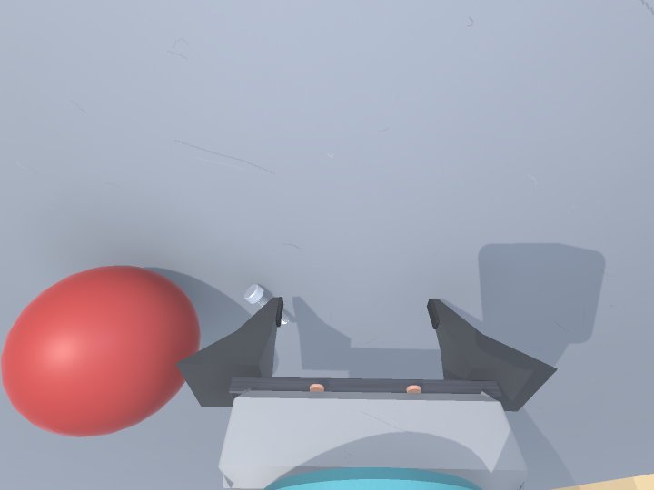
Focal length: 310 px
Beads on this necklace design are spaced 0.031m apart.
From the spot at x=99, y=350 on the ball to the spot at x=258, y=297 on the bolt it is 0.067m.
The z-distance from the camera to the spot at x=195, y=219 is 0.137m.
